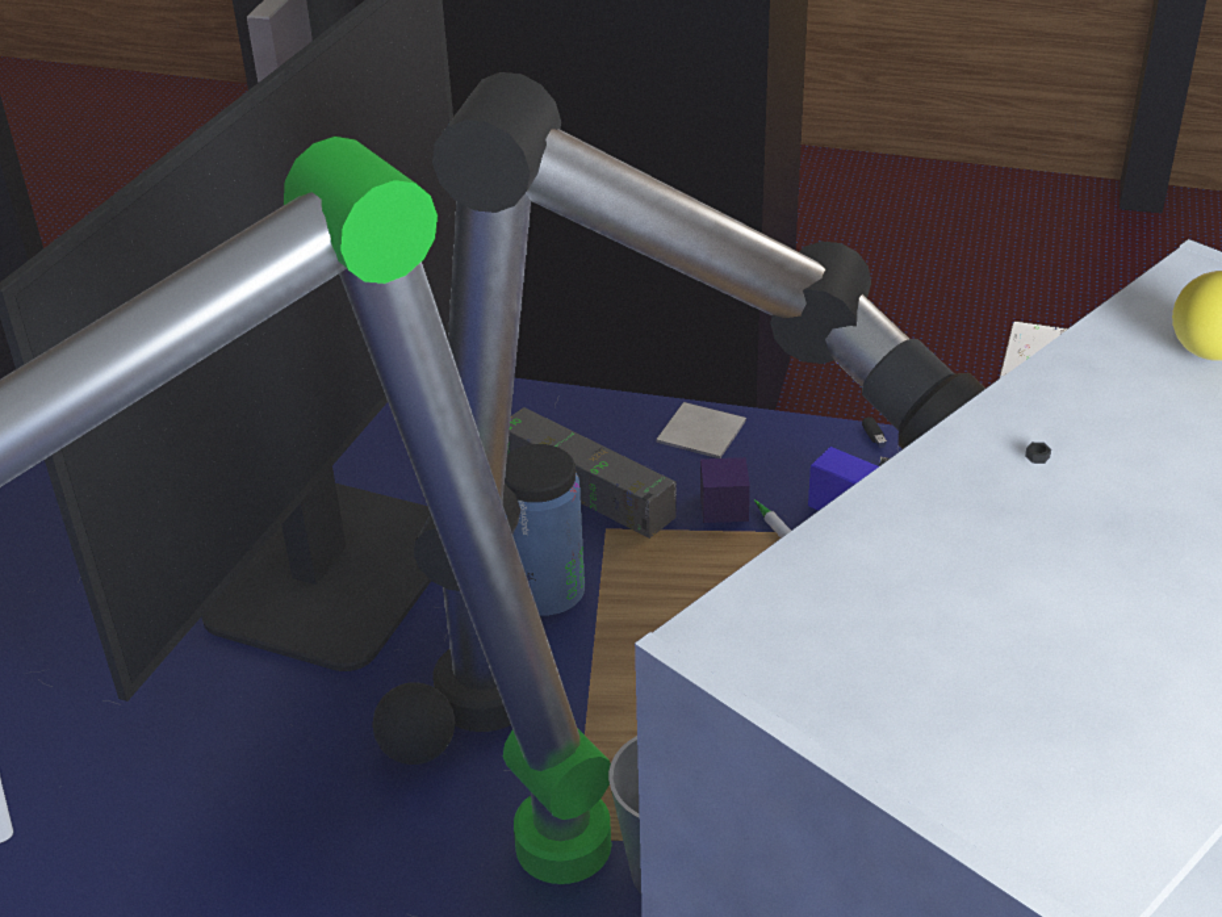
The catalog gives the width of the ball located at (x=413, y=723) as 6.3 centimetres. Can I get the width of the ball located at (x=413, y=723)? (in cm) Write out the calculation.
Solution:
Physical span = 6.3 cm (from the question)
Answer: 6.3 cm
